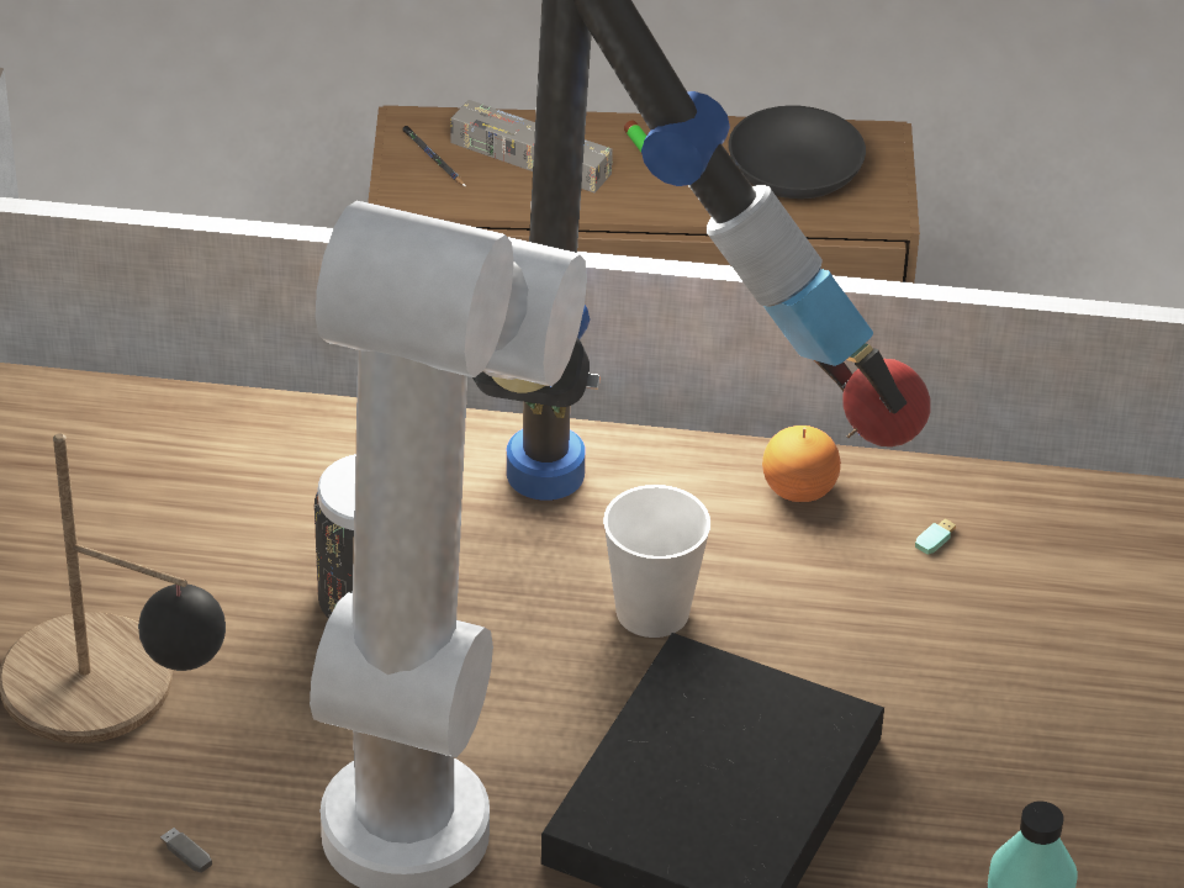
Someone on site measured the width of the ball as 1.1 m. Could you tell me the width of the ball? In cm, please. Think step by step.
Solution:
1.1 m can't be right, so I'll go by the picture.
Distance ≈ 264.8 cm
Edge pixels: (138, 627), (225, 627)
Size in pixels = 225 - 138 = 87 px
Focal length ≈ 3480 px
Physical size = distance × size in pixels / focal length = 264.8 × 87 / 3480 = 6.6 cm
